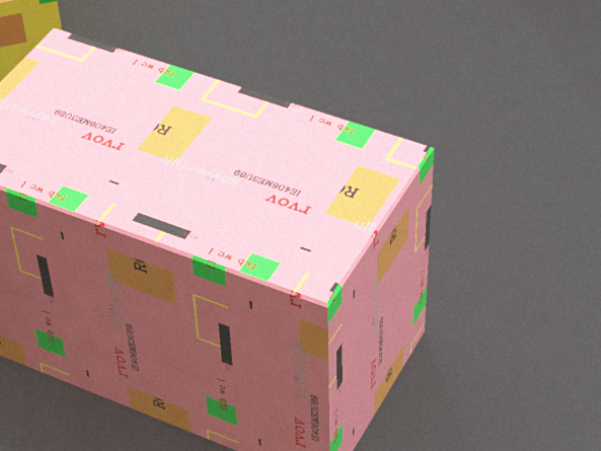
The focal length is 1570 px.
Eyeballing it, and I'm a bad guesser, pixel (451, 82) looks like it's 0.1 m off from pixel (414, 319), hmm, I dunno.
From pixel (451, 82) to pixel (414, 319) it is 0.132 m.
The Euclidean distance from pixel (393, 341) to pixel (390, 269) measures 0.034 m.
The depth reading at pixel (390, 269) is 0.429 m.
